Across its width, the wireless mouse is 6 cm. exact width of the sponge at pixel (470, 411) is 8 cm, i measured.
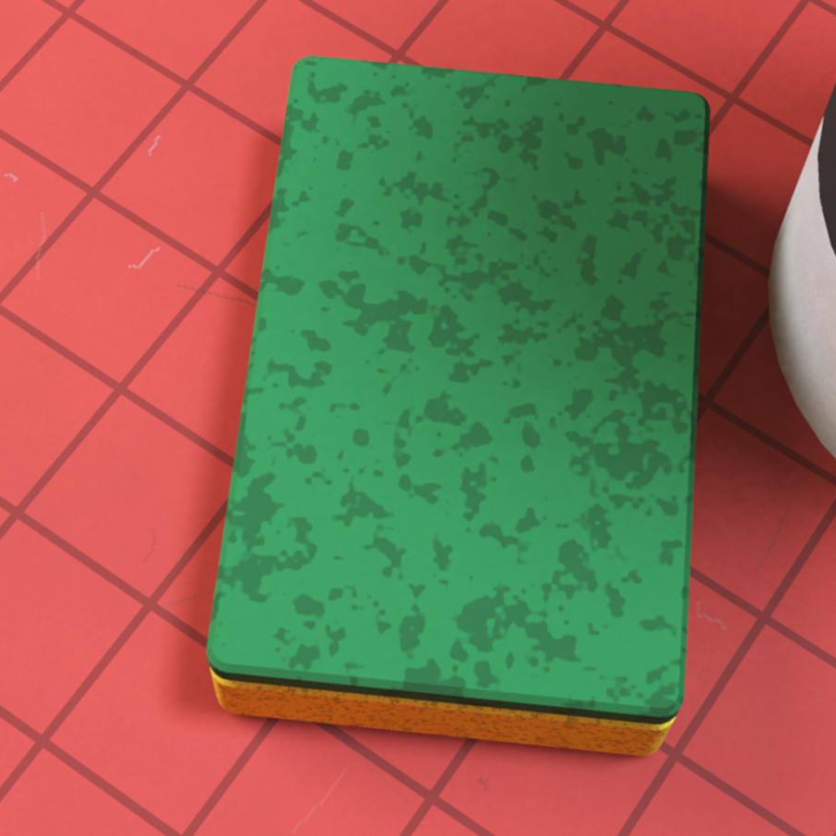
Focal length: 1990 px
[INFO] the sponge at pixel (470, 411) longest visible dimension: 13 cm
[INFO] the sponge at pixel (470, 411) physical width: 8 cm
